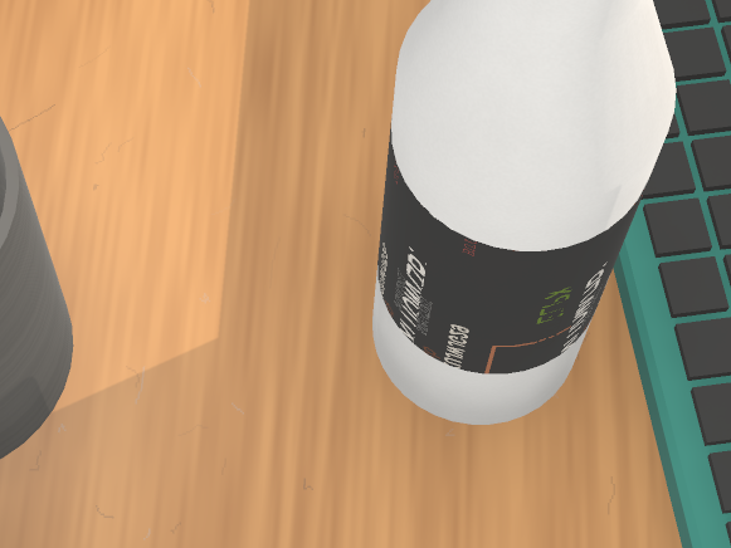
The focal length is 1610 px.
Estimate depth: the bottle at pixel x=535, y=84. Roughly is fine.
approx. 31 centimeters
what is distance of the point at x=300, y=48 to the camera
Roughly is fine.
approx. 51 centimeters
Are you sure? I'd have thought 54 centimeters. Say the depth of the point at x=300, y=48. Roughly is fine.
approx. 51 centimeters
